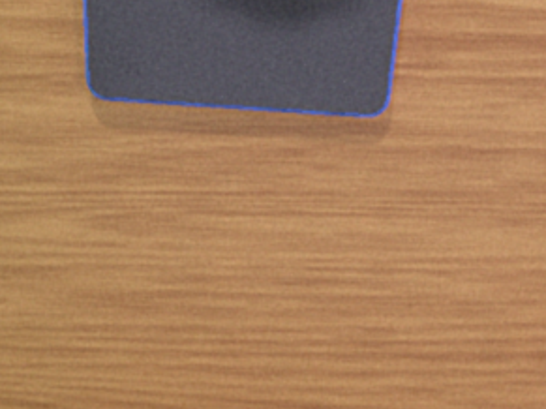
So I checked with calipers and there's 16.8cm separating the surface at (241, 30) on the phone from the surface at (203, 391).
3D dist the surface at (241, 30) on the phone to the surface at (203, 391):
16.8cm
